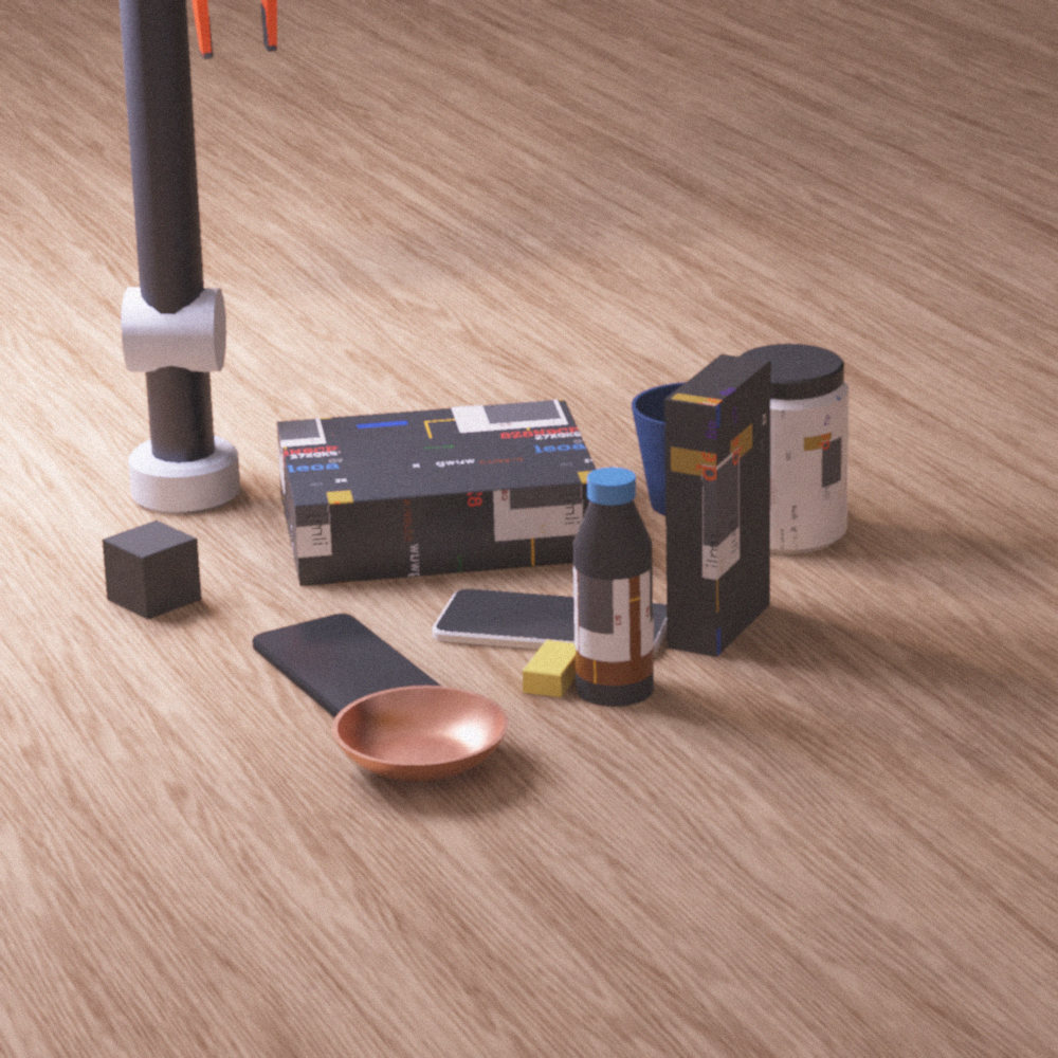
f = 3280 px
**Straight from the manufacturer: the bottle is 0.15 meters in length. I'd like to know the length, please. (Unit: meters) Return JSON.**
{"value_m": 0.15}

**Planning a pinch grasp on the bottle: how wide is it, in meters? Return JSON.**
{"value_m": 0.05}

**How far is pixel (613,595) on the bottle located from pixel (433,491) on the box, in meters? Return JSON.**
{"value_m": 0.24}

